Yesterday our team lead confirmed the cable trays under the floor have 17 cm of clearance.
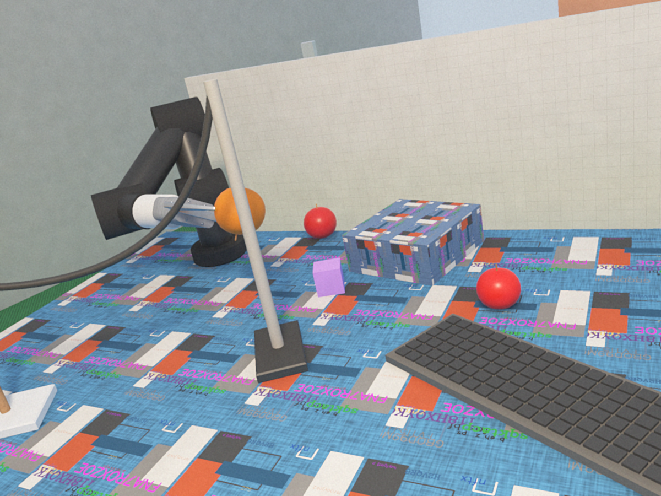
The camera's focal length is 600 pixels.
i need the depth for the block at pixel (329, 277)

About 98.7 cm from the camera.

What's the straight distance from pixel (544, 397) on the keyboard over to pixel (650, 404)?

I get 10.1 cm.

